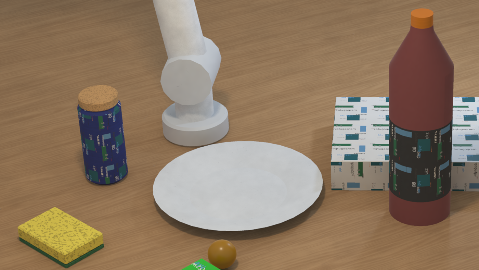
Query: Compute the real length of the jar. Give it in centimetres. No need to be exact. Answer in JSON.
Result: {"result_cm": 15}
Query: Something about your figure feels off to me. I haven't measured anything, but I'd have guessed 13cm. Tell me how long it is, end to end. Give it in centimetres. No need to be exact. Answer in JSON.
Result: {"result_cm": 15}
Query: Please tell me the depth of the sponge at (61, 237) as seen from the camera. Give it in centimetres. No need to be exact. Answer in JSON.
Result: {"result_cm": 197}
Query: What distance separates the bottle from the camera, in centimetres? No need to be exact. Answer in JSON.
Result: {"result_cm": 191}
